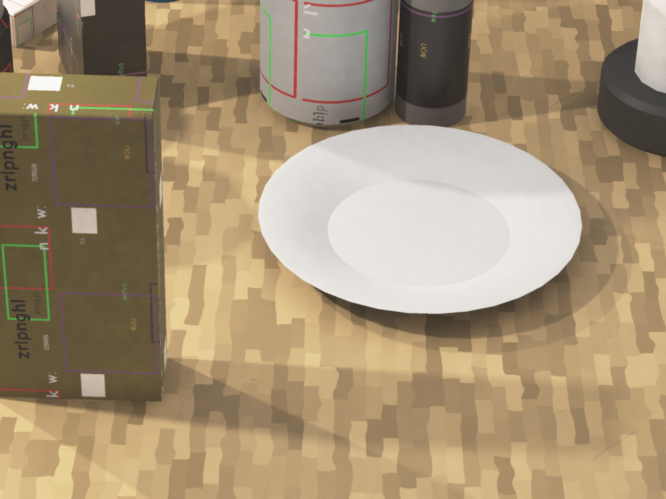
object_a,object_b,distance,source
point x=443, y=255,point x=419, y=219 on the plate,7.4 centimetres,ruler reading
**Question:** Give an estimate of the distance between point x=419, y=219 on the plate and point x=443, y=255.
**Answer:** 7.4 centimetres

